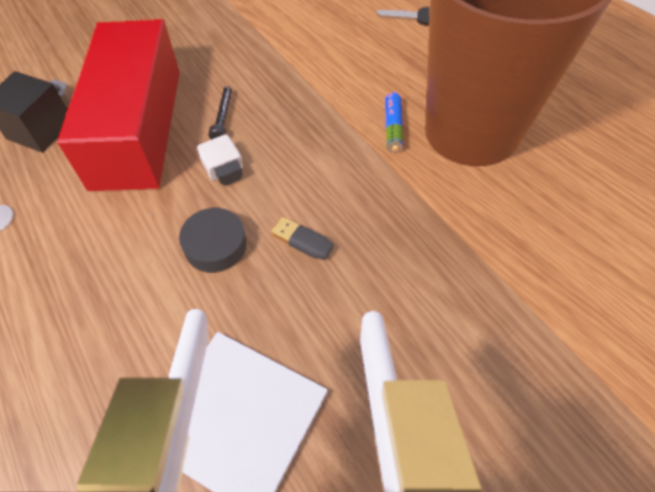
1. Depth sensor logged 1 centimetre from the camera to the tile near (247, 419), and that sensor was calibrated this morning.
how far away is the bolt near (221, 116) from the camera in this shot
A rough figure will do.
34 centimetres
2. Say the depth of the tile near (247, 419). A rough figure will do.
It looks closer to 24 centimetres, so I'd double-check that 1 centimetre.
